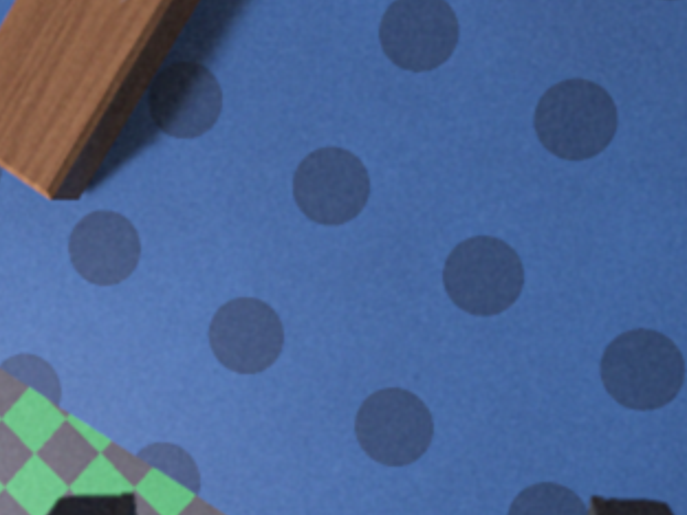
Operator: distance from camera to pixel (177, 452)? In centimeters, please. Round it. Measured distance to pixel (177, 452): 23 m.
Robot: It looks closer to 23 cm, so I'd double-check that 23 m.
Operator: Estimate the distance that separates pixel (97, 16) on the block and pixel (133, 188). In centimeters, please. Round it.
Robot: About 4 cm apart.
